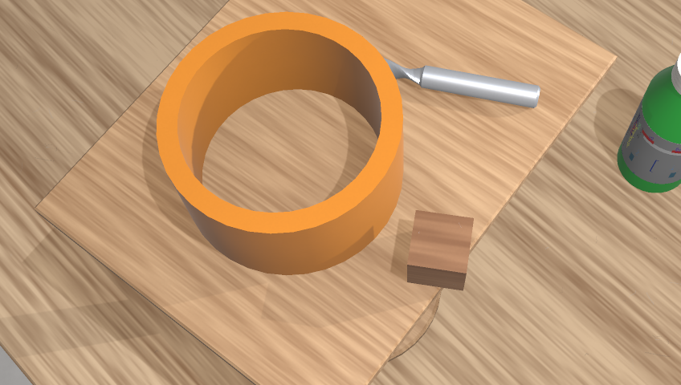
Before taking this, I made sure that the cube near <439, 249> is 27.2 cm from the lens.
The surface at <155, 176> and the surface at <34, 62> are 24.3 cm apart.
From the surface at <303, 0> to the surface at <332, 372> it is 12.7 cm.
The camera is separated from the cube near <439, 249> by 27.2 cm.
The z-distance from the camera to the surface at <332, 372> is 27.7 cm.
